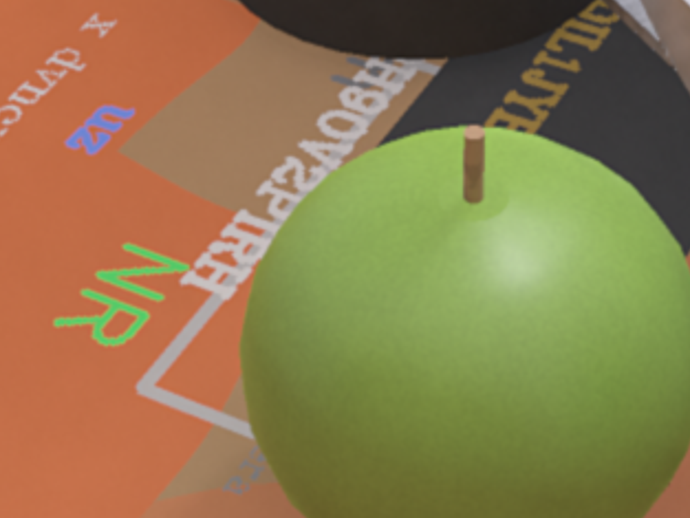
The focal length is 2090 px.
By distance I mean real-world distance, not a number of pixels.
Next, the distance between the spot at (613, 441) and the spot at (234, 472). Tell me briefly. It comes to 2.7 inches.
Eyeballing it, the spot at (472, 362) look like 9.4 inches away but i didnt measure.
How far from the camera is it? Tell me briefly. I'd say 9.5 inches.
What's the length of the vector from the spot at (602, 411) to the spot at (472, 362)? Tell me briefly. approx 0.7 inches
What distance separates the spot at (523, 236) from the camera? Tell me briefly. Looks like 9.8 inches.
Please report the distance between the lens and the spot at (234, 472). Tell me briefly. I'd say 11.6 inches.
